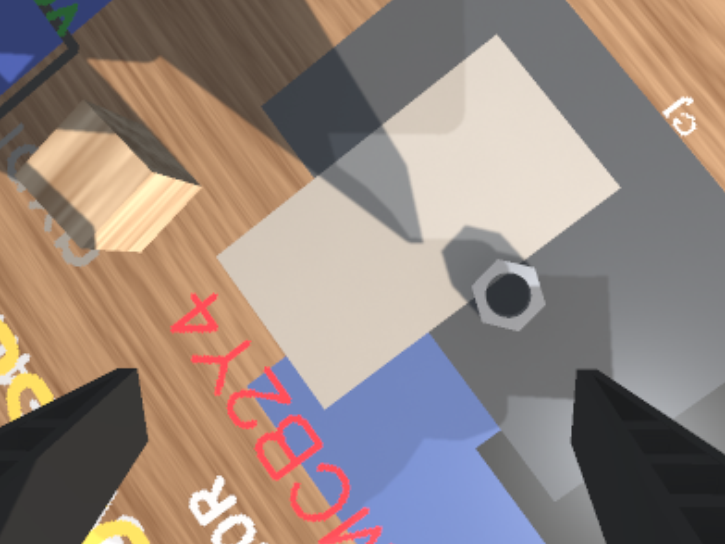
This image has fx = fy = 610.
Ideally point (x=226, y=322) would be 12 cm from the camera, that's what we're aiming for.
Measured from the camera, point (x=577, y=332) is 12 cm away.
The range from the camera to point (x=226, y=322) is 14 cm.
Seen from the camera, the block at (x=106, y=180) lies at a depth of 12 cm.
